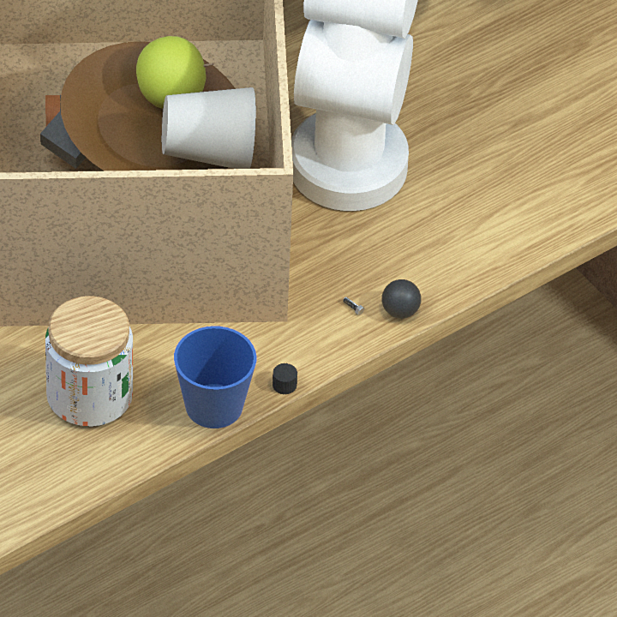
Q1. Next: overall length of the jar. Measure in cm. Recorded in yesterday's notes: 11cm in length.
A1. 11

